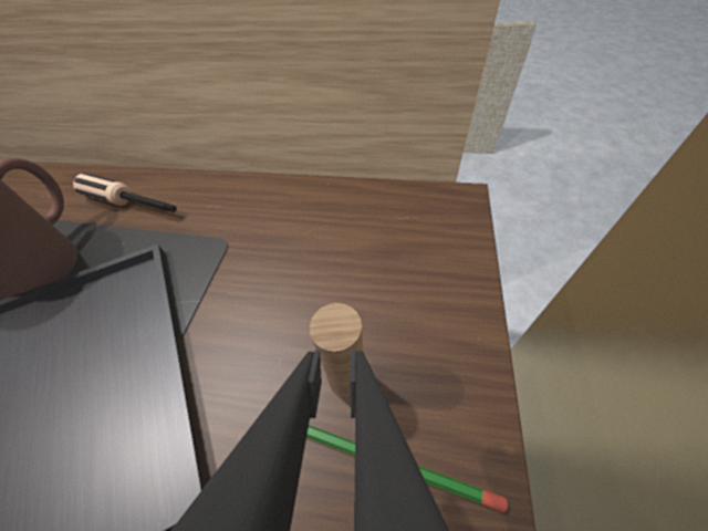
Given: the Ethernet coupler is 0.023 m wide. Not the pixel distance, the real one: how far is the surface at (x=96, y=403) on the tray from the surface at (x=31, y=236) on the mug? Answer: 0.158 m
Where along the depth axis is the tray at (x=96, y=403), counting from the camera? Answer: 0.247 m
